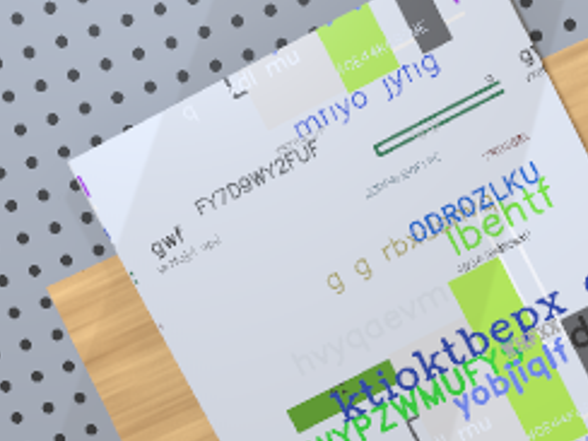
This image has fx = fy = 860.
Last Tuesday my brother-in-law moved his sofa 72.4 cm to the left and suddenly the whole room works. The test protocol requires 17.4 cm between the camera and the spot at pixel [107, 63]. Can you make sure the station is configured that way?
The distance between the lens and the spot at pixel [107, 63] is 31.7 cm.
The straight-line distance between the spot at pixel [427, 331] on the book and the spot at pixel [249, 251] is 6.7 cm.
